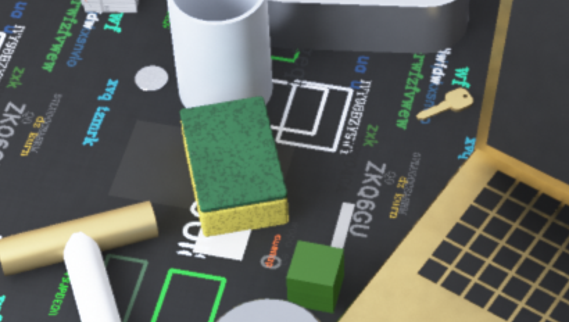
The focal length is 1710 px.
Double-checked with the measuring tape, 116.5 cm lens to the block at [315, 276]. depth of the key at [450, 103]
approx. 129.9 cm

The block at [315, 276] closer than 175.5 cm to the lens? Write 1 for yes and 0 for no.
1

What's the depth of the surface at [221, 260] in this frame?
approx. 121.7 cm

